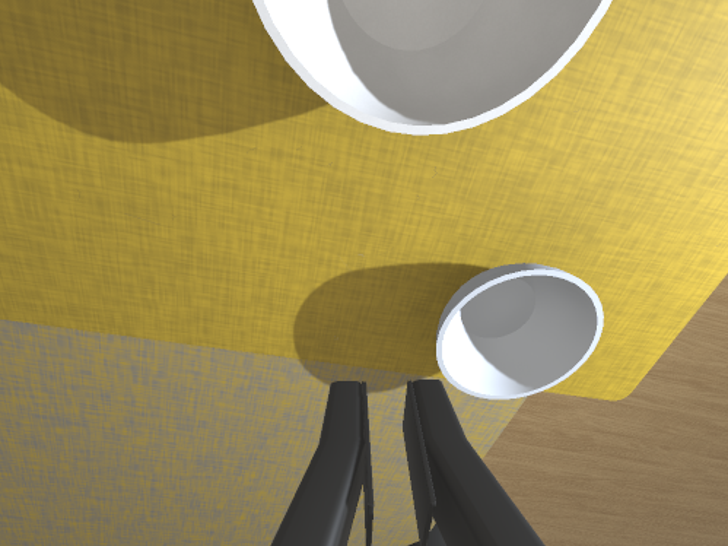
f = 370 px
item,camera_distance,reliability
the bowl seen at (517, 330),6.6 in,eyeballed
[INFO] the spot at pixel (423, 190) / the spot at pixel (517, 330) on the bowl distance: 4.2 in
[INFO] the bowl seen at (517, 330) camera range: 8.8 in
